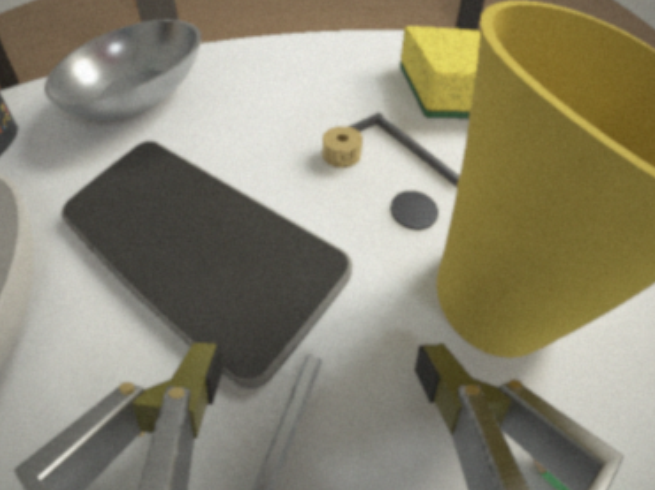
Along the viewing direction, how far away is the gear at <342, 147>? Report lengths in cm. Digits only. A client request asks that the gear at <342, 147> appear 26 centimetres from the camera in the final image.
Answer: 19.8
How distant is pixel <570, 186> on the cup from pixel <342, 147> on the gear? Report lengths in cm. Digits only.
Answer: 14.3
